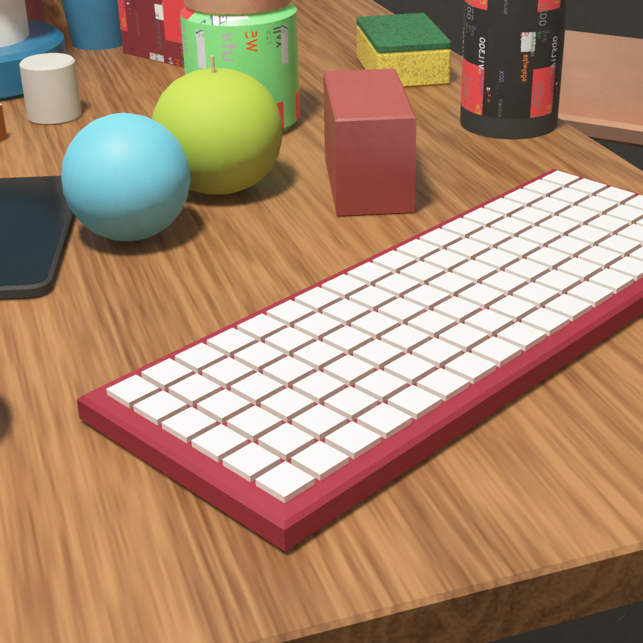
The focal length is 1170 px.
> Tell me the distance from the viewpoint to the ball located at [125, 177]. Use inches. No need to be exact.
~25 in.
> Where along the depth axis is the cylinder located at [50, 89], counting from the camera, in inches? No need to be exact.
~33 in.
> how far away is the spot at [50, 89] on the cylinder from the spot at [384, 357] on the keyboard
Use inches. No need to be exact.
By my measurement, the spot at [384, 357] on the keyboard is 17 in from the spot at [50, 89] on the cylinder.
17 in.
